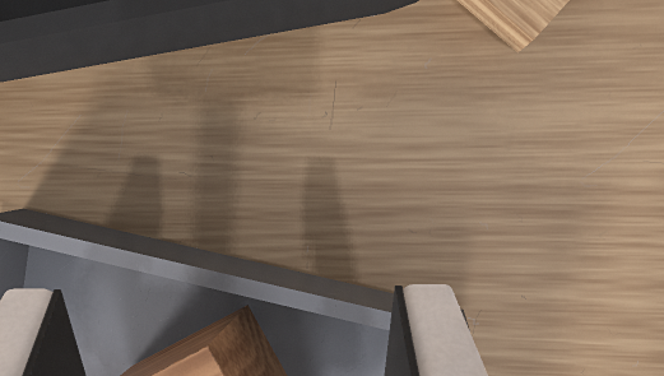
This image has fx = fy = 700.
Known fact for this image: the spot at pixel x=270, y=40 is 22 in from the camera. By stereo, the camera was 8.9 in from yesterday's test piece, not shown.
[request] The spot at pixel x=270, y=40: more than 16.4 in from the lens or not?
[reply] Yes.
